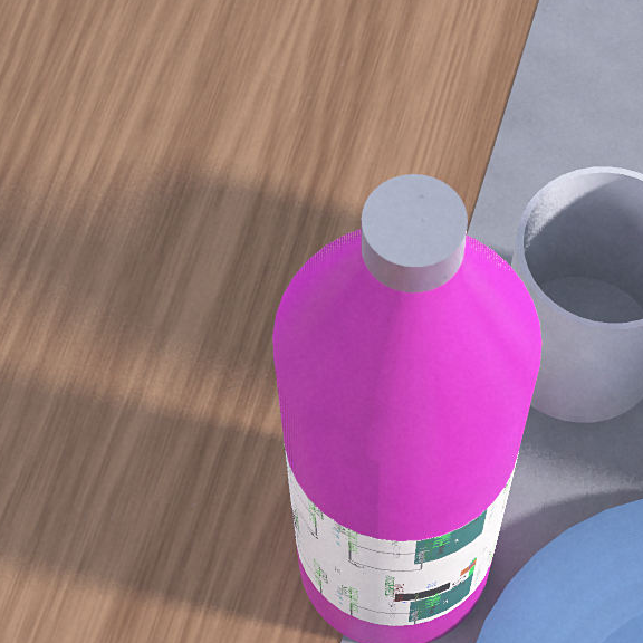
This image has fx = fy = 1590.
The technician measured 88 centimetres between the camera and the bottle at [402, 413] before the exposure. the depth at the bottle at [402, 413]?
88 centimetres
